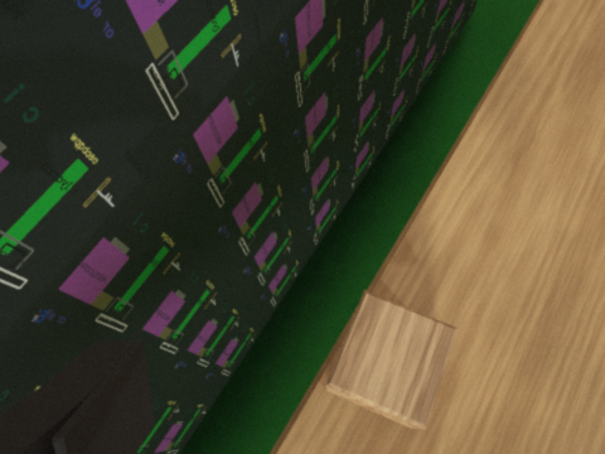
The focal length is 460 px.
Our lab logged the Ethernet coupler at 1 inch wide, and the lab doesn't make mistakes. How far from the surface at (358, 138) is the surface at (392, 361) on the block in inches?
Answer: 31.9 inches
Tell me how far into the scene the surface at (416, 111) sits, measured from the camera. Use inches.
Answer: 47 inches
